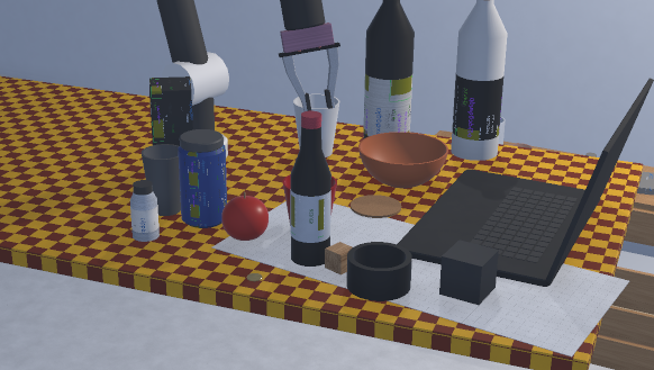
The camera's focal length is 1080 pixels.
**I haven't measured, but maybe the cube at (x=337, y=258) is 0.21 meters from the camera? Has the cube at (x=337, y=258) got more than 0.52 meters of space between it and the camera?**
yep

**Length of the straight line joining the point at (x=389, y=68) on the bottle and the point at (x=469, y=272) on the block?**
0.56 meters

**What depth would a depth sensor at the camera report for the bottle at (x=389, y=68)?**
1.95 meters

